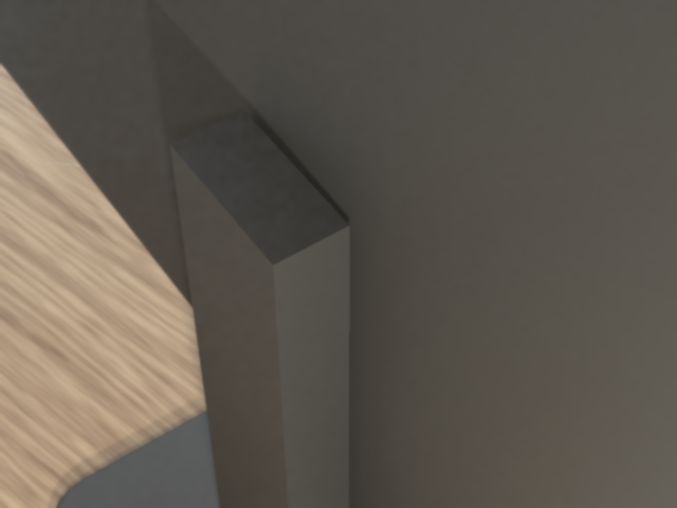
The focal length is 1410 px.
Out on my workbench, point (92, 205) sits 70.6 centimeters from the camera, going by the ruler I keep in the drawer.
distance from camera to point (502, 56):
26.2 centimeters
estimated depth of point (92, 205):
70.6 centimeters
